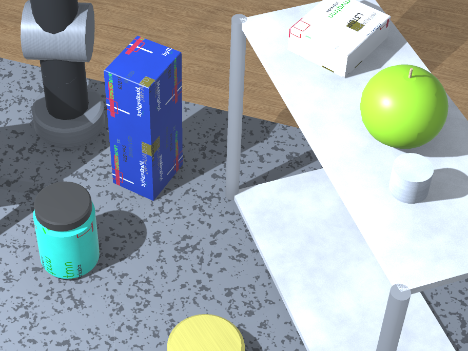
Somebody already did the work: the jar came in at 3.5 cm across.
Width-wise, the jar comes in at 3.5 cm.
